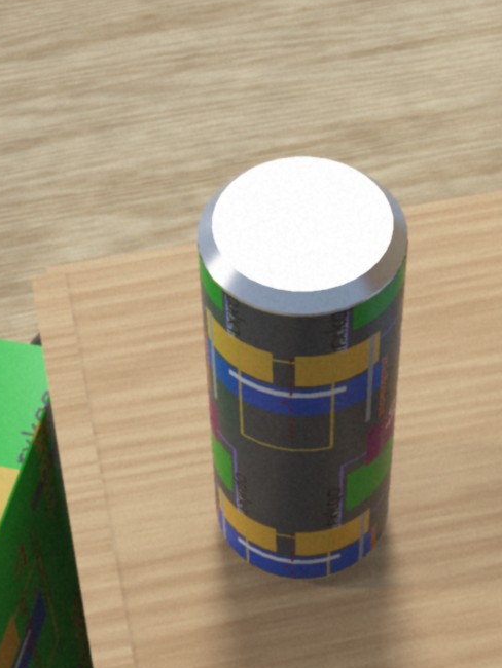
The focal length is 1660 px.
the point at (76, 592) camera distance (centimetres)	73.2
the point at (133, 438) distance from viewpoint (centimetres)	53.7
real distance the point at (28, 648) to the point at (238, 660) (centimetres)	20.3
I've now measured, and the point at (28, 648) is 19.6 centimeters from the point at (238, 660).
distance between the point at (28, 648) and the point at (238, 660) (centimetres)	19.6
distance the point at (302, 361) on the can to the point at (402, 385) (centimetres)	13.4
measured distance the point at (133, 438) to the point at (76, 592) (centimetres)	20.7
